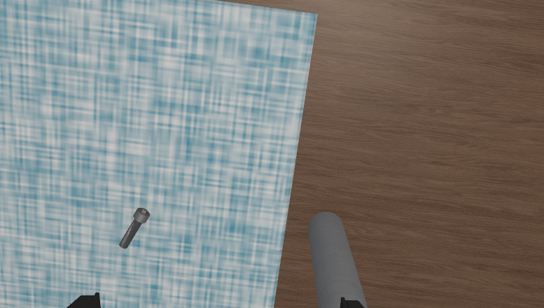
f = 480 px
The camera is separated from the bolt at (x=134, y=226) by 31.2 centimeters.
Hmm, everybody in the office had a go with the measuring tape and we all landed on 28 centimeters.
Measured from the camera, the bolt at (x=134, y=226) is 28 centimeters away.
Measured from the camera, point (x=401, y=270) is 113.8 centimeters away.
